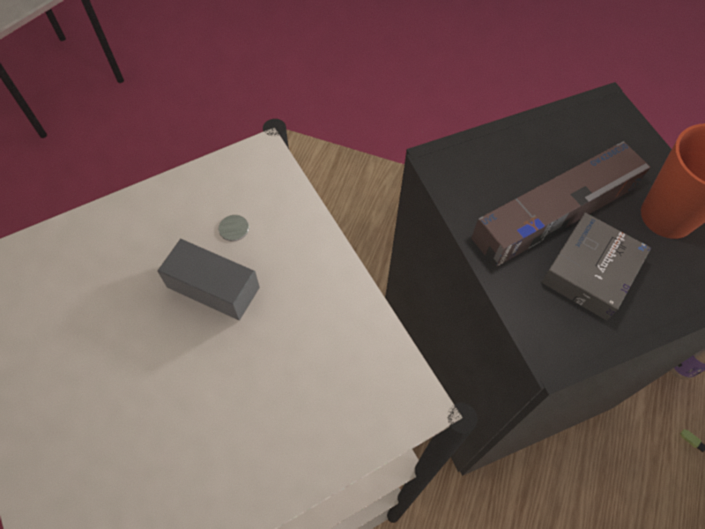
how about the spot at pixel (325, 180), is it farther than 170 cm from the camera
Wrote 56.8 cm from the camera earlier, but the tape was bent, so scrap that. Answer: No
